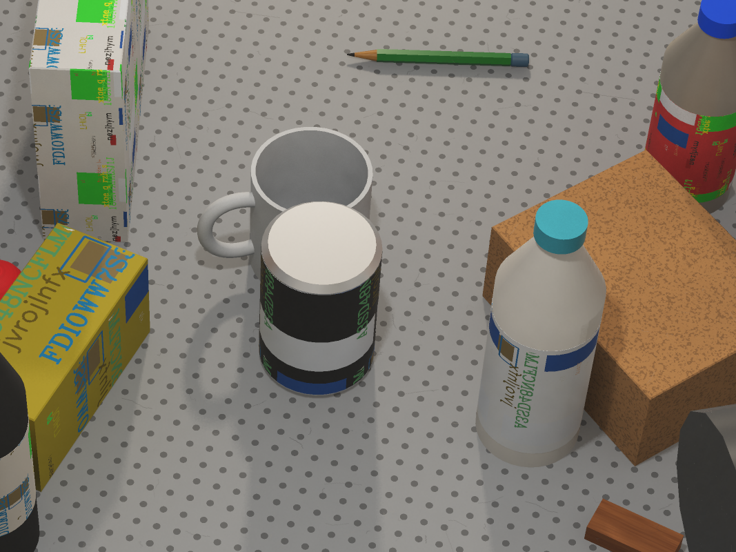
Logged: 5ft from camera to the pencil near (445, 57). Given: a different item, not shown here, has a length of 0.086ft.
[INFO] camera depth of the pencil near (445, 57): 5ft
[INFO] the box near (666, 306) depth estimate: 4ft
